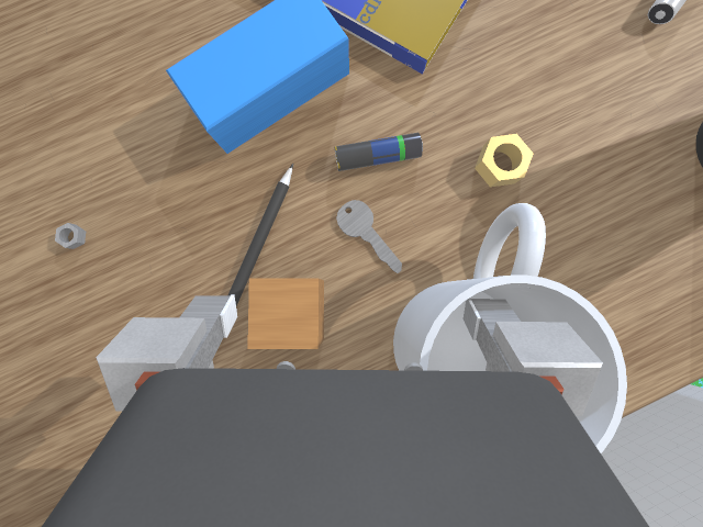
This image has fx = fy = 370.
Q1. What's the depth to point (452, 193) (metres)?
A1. about 0.225 m

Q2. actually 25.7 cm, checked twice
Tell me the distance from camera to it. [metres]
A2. 0.257 m

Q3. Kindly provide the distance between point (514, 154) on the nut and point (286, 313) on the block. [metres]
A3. about 0.183 m

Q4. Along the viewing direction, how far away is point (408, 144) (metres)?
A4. about 0.243 m

